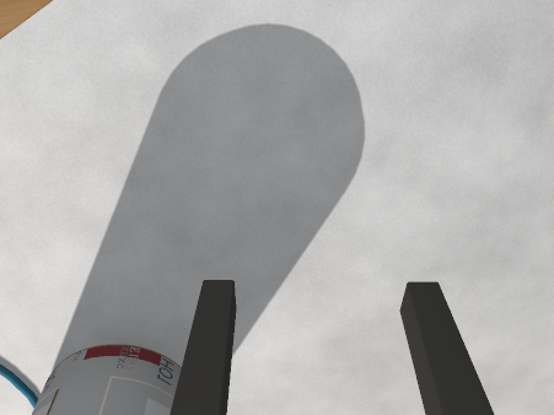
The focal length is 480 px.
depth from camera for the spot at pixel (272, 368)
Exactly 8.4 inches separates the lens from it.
8.4 inches

